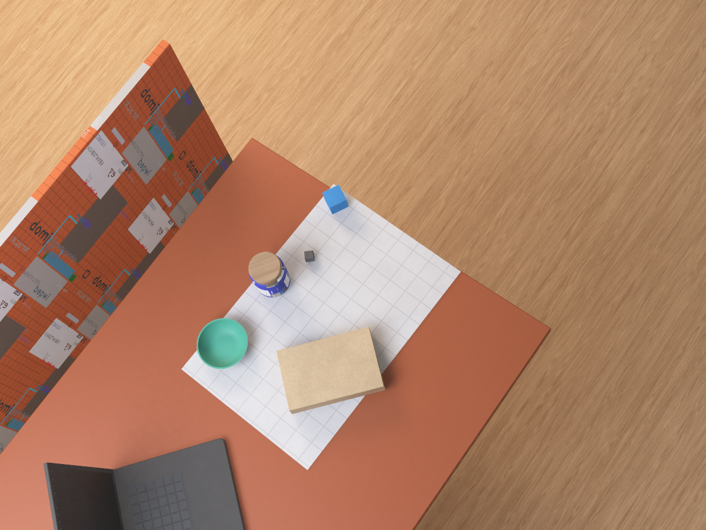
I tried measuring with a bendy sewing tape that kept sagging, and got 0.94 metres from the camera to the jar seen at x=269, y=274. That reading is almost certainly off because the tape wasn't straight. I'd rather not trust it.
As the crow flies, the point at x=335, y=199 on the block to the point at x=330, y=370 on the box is 0.37 metres.
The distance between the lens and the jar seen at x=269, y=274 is 2.05 metres.
